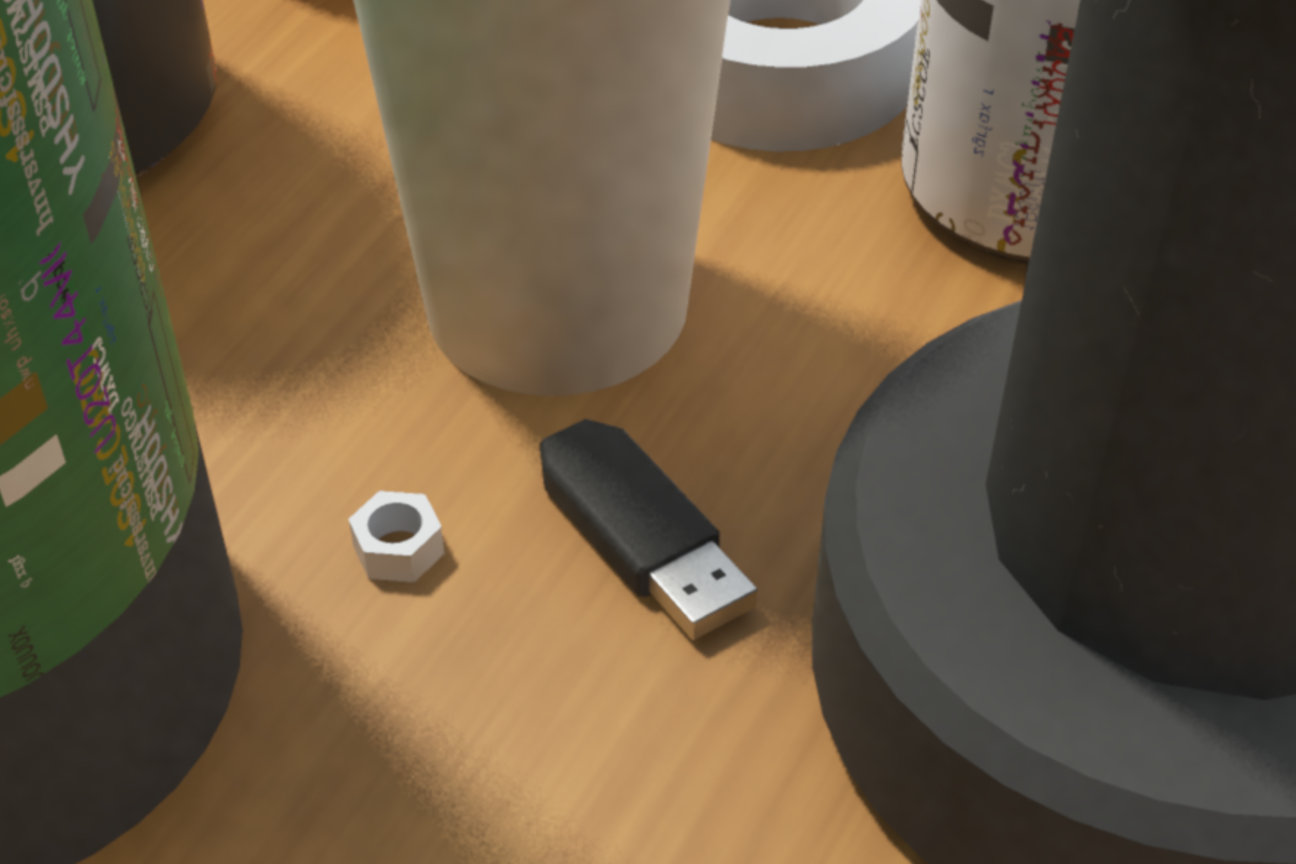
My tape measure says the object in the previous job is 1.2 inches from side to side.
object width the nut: 0.6 inches
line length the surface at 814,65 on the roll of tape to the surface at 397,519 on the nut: 4.8 inches
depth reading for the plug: 12.1 inches
